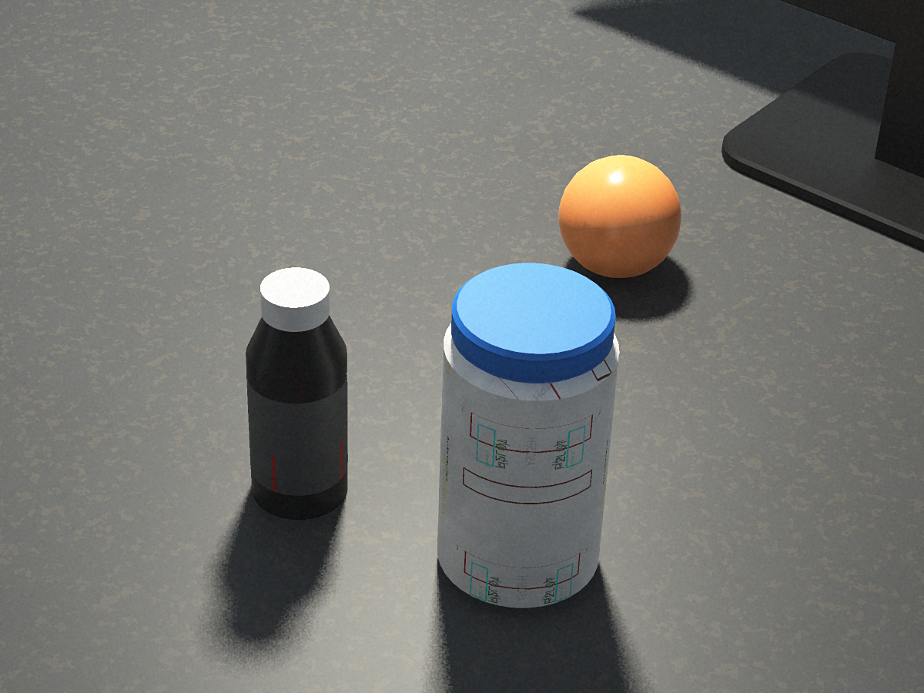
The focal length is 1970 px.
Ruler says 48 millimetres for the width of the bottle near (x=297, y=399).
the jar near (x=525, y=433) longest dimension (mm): 165
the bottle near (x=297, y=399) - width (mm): 48
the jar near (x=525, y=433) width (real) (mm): 77
